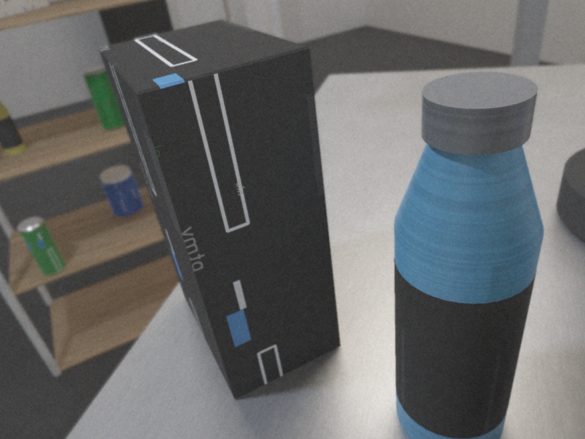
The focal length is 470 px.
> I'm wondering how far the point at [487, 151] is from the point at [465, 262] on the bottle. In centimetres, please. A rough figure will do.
Roughly 3 cm.
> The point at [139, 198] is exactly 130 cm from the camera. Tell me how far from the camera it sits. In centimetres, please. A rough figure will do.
130 cm.
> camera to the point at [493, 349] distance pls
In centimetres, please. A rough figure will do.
Roughly 16 cm.
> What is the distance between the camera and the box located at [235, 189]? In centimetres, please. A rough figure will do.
Roughly 18 cm.
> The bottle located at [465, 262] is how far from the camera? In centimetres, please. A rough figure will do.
Roughly 14 cm.
